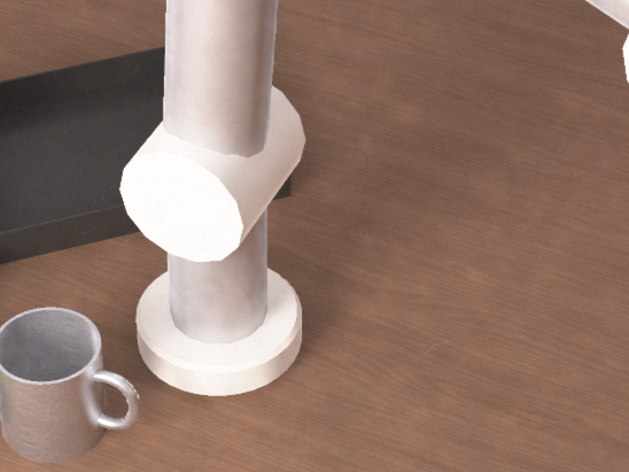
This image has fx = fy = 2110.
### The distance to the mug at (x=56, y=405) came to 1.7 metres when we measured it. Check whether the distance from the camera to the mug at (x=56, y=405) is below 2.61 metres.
yes

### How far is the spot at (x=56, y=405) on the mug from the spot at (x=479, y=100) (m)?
0.61

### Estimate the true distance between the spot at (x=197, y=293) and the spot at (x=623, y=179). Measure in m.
0.48

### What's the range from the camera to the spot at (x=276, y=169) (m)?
1.7

